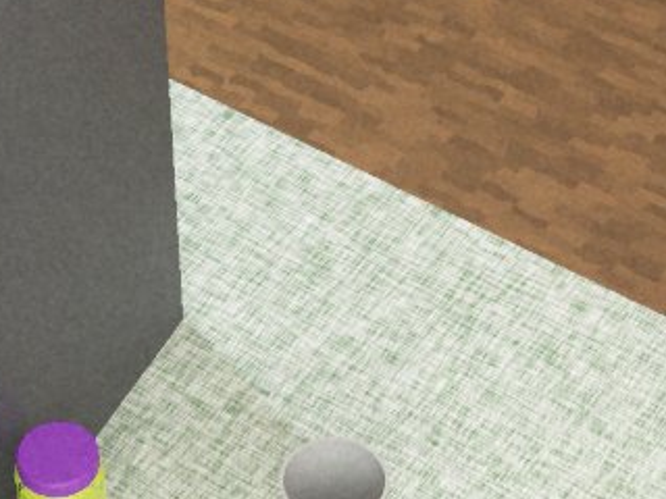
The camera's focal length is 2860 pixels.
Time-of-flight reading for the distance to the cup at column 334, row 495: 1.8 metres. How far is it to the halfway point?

0.9 metres

